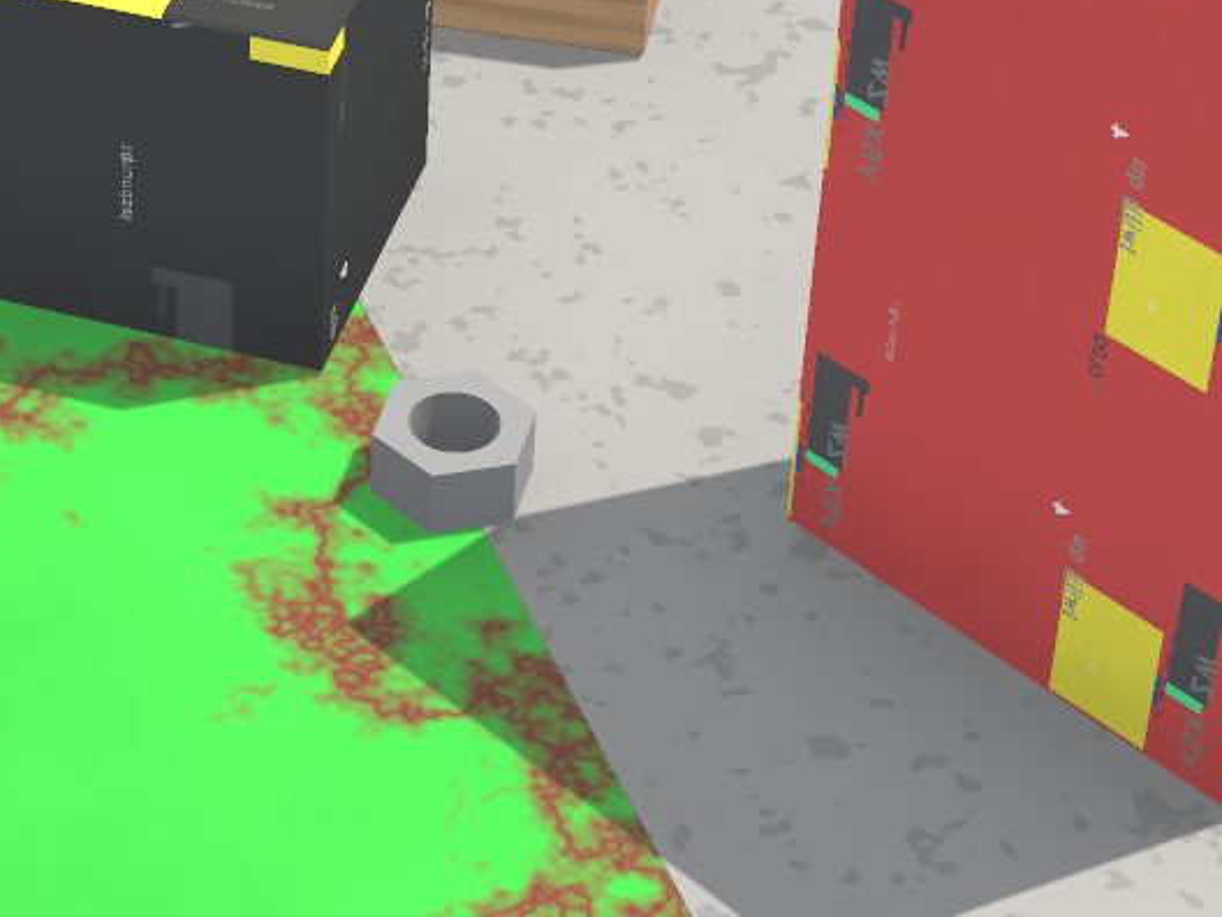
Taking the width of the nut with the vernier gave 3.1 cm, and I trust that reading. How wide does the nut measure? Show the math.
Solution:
Actual size ≈ 3.1 cm (given)
Answer: 3.1 cm
